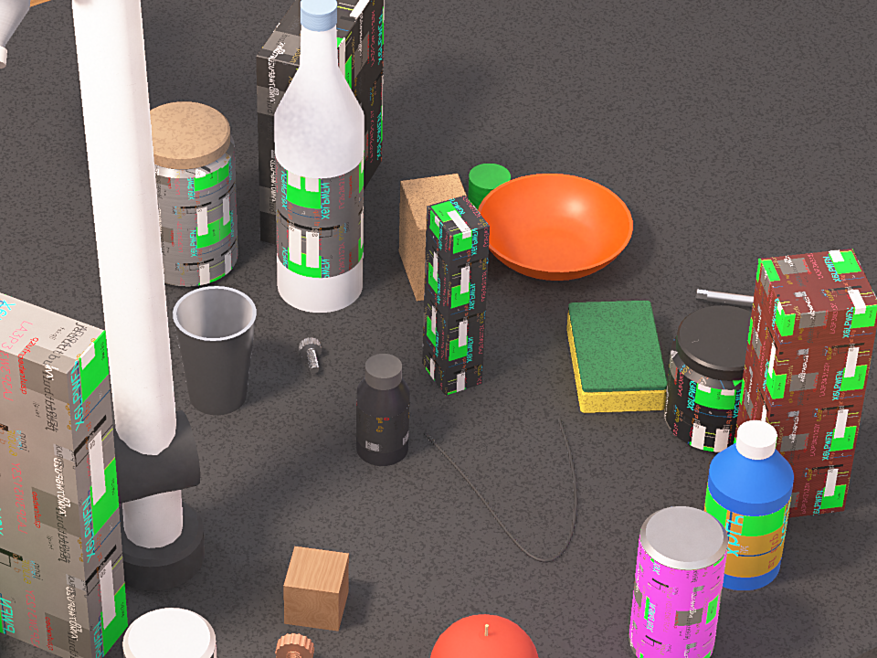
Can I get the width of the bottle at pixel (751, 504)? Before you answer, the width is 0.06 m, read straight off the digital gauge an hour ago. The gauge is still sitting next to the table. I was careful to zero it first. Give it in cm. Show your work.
True span ≈ 6.0 cm, as given
So the width is 6.0 cm.
